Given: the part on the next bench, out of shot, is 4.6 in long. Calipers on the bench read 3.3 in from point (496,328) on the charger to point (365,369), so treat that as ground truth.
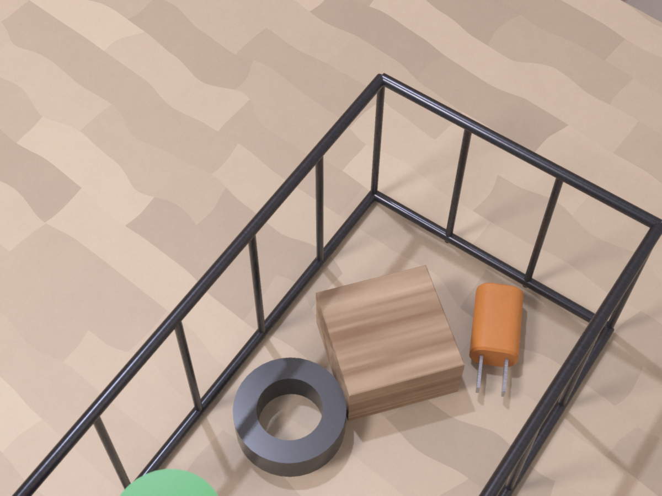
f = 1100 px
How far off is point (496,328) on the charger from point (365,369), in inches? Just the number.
3.3
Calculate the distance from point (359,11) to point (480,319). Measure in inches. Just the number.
10.4
